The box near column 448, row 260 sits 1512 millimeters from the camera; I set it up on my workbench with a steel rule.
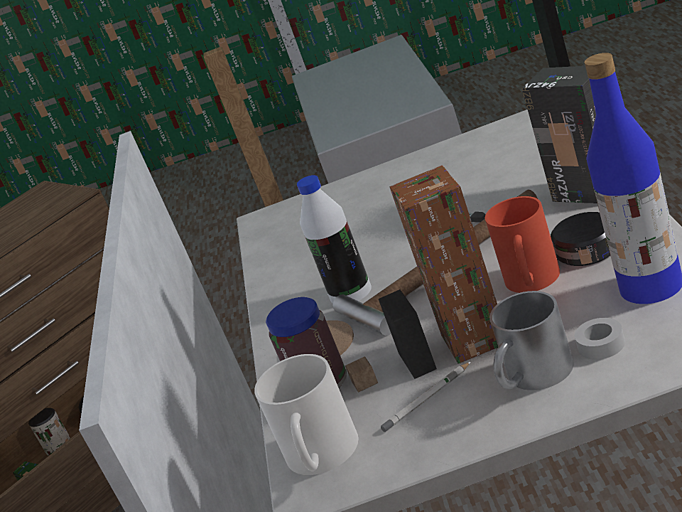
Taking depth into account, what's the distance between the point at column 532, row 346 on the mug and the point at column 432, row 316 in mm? about 299 millimeters
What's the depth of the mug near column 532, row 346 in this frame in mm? about 1440 millimeters
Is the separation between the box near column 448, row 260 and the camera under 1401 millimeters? nope
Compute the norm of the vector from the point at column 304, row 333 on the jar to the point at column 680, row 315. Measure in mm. about 528 millimeters
